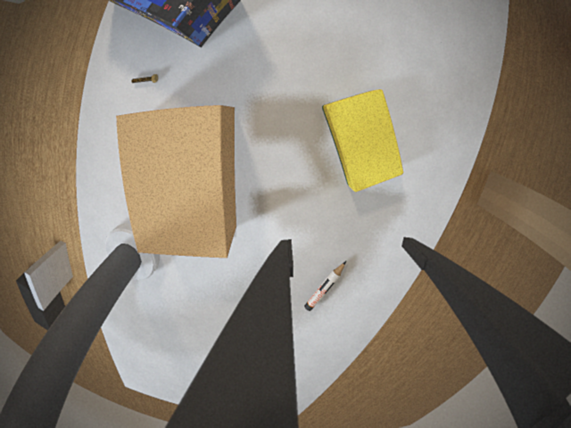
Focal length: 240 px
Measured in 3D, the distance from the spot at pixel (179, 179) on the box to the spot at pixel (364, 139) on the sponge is 8 inches.
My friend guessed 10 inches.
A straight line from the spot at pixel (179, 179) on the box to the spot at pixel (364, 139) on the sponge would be 8 inches long.
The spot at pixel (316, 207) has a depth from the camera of 12 inches.
